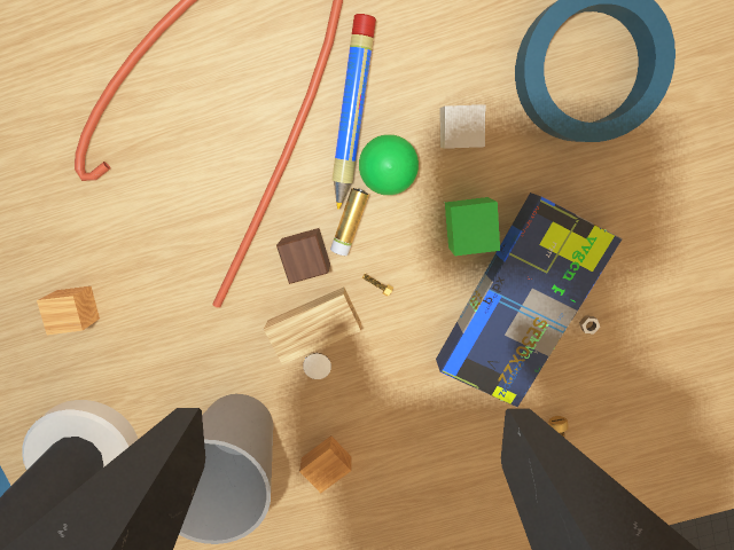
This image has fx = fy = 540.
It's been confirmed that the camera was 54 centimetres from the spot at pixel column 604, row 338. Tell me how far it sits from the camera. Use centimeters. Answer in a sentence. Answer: You said it's 54 centimetres.
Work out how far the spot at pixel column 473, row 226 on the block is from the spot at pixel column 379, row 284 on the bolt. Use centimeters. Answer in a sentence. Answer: It comes to 10.6 centimetres.
